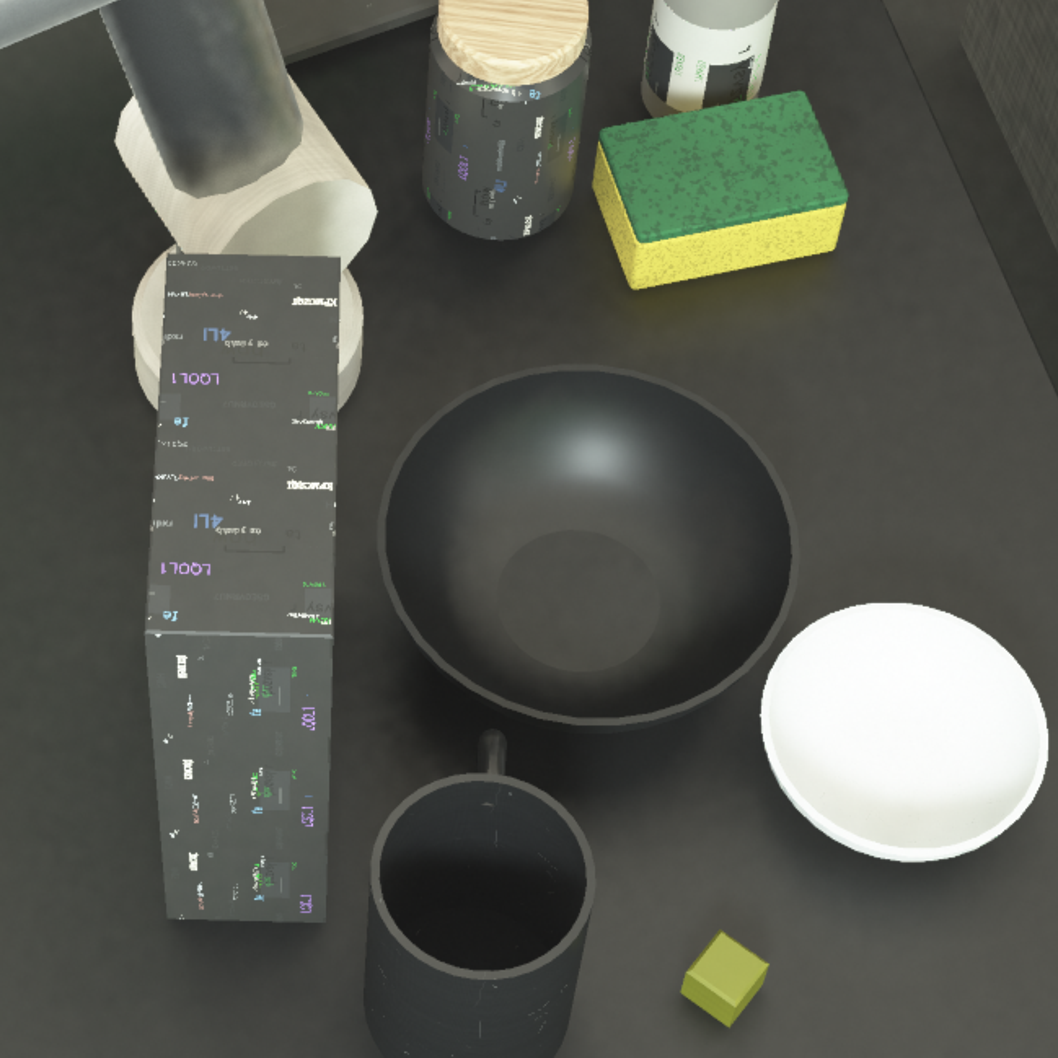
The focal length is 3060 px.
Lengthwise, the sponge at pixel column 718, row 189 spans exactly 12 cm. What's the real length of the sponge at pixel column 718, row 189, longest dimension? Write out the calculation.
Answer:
True size = 12.0 cm (from the question)
Answer: 12.0 cm
